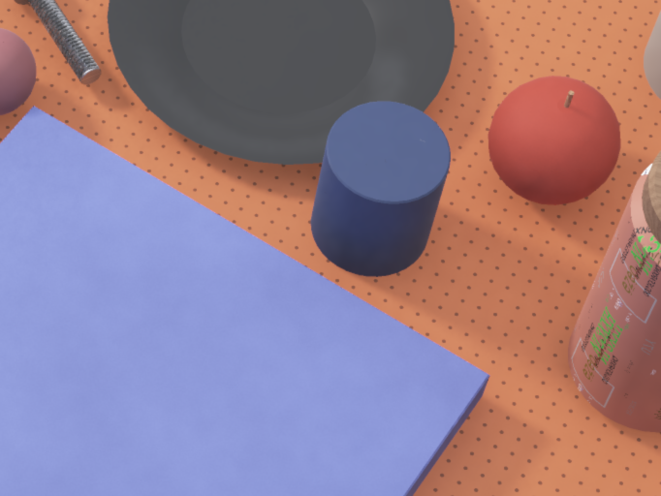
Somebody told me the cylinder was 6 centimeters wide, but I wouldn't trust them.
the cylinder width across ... 5.4 centimeters
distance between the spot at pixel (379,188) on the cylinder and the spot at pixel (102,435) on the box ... 16.6 centimeters
